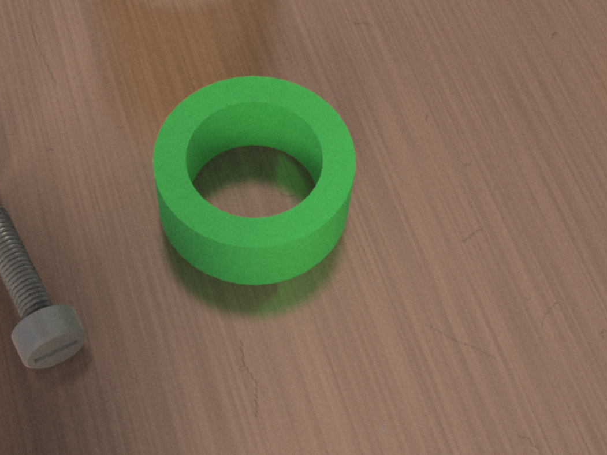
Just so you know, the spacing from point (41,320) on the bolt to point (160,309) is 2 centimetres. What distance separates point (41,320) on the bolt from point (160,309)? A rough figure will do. 2 centimetres
